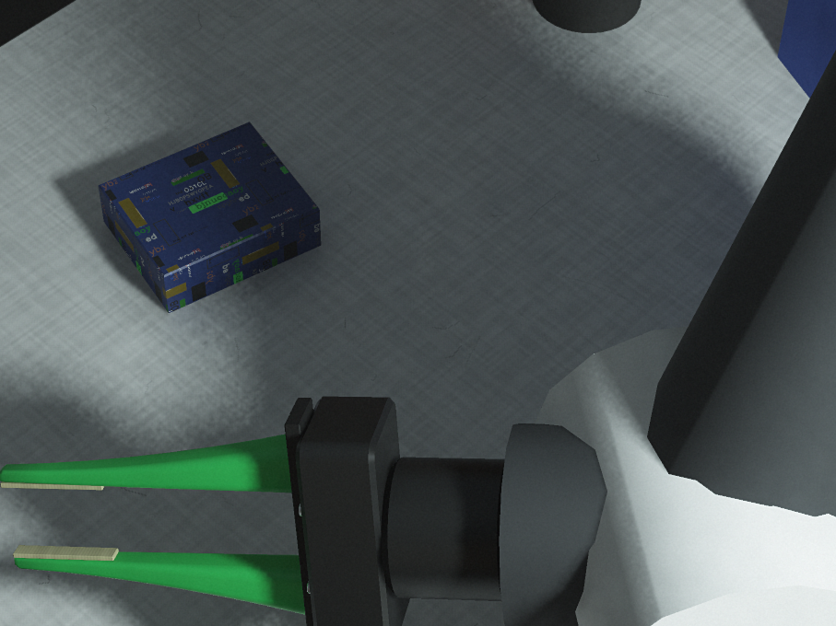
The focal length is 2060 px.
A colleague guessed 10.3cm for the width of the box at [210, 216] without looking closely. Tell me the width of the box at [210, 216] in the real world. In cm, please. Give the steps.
Depth: about 100.6 cm
Edge pixels: (125, 253), (293, 177)
Span in the image = sqrt((293 - 125)^2 + (253 - 177)^2) = 184 px
True span = depth * span in the image / focal length = 100.6 * 184 / 2060 = 9.0 cm
